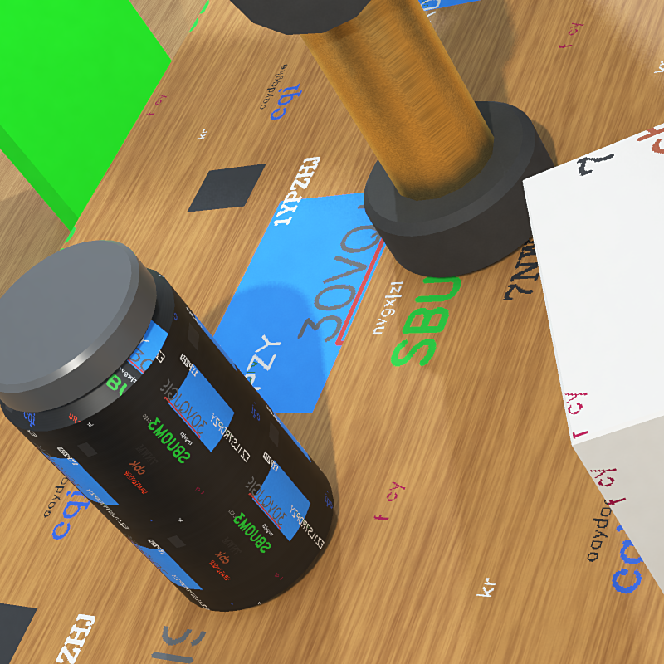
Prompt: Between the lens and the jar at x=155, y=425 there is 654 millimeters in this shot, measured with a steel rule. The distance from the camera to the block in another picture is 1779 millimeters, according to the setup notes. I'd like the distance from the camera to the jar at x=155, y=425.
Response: 654 millimeters.

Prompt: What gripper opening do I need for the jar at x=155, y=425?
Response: Around 96 millimeters.

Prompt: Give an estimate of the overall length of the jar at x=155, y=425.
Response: Around 208 millimeters.

